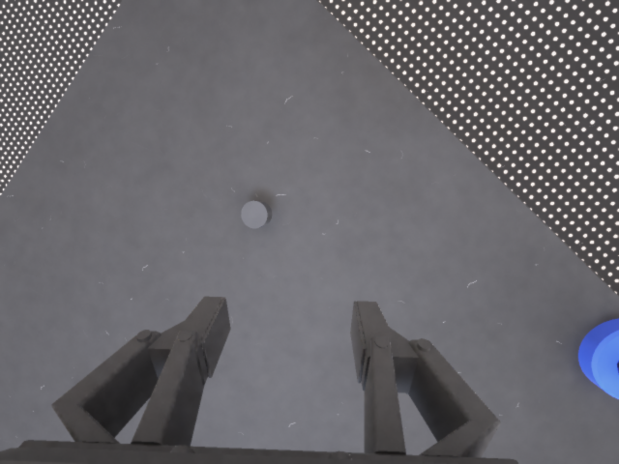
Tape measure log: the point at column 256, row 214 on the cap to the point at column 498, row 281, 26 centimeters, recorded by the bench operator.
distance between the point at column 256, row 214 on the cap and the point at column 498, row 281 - 26 centimeters.
